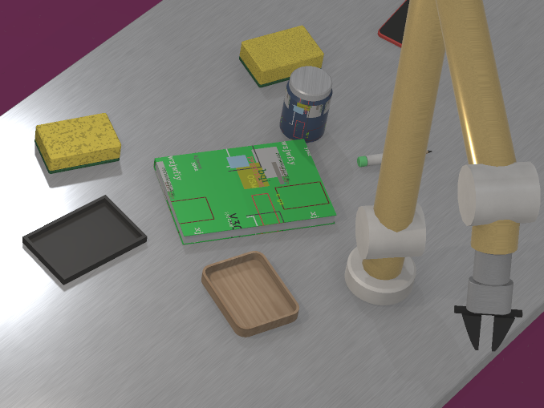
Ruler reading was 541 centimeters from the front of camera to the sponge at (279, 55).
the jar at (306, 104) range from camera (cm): 523
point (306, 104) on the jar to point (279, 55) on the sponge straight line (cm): 22
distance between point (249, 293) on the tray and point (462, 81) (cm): 81
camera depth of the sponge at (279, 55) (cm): 541
